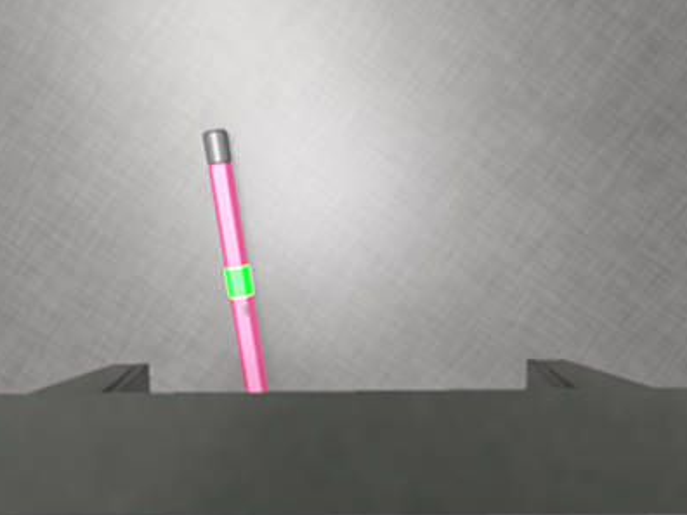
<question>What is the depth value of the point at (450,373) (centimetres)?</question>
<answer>approx. 23.6 centimetres</answer>
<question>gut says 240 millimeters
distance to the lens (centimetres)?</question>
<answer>approx. 23.6 centimetres</answer>
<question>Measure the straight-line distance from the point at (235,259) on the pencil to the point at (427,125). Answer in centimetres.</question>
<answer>approx. 9 centimetres</answer>
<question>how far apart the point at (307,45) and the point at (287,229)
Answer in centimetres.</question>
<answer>approx. 7.1 centimetres</answer>
